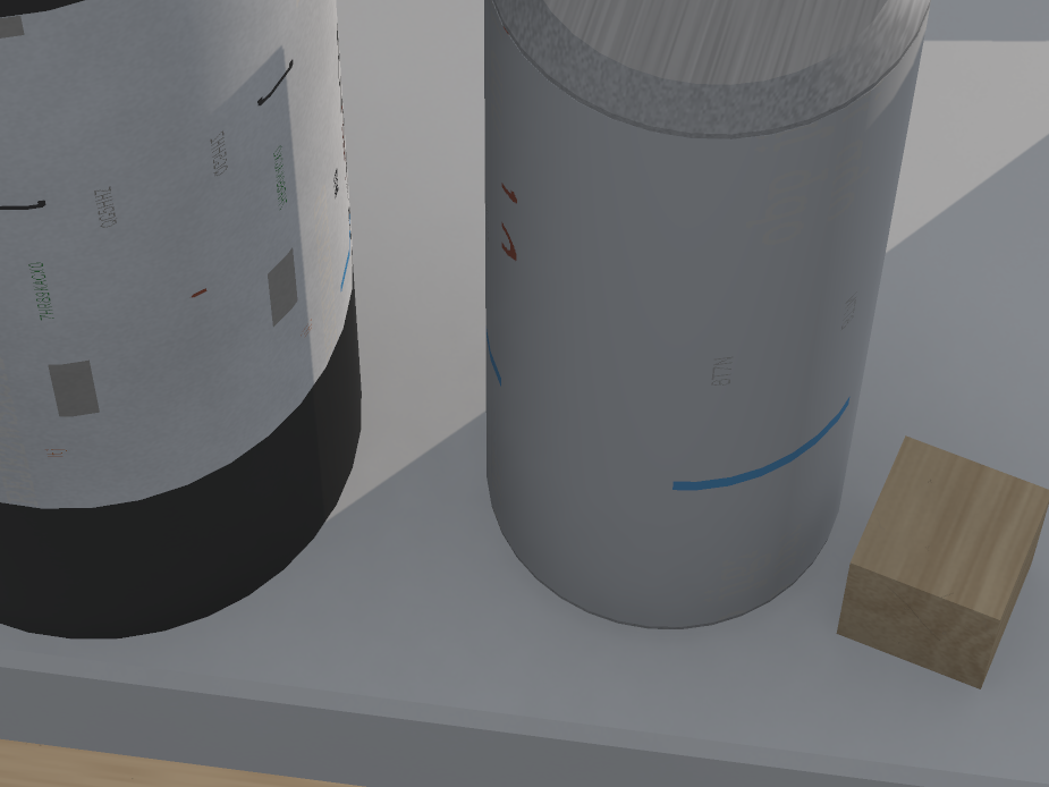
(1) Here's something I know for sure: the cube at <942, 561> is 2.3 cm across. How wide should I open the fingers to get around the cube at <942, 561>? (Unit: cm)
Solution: 2.3
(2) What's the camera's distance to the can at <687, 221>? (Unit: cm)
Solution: 39.4
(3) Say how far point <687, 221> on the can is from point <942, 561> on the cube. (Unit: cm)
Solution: 9.6
